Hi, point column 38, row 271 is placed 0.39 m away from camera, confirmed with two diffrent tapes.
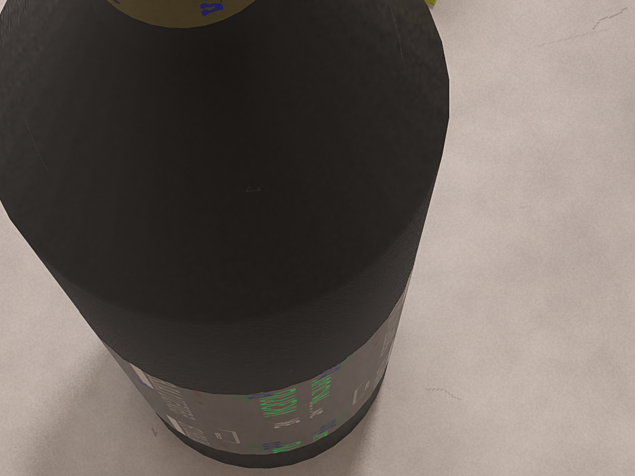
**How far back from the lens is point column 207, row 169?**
That's 0.176 m.

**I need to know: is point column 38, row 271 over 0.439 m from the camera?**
No.

